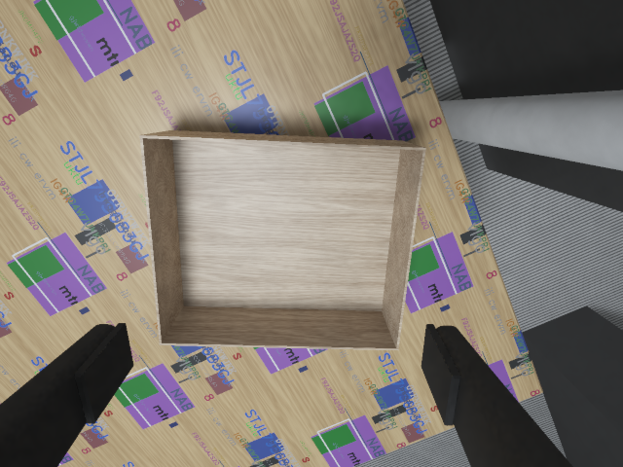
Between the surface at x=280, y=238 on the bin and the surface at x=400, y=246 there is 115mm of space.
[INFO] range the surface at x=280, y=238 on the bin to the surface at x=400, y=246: 115mm.
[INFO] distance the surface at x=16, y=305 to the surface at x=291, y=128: 336mm.
